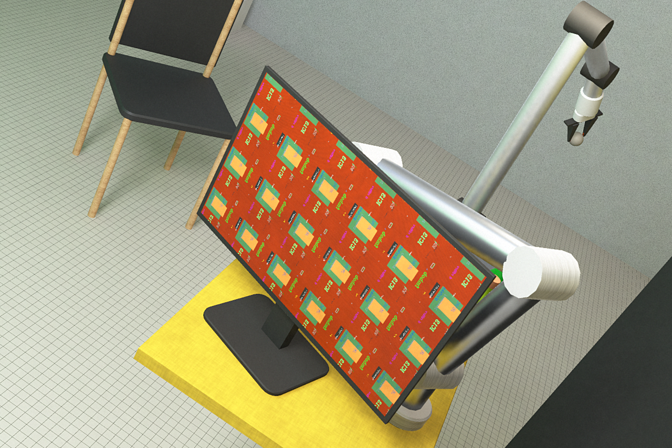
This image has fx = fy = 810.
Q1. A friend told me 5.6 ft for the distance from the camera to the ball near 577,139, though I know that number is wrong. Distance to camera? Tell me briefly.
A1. 7.3 ft, roughly.

